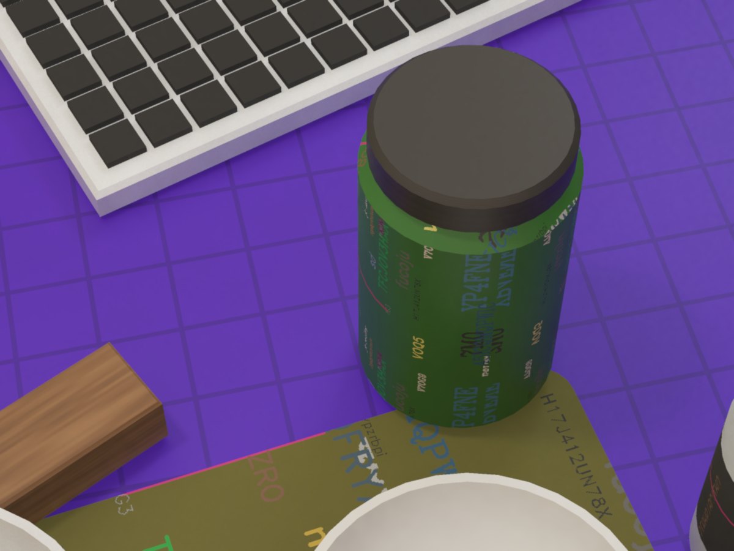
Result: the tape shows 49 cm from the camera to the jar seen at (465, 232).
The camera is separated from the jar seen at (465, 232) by 49 cm.
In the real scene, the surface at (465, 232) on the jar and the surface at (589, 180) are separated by 16 cm, point to point.
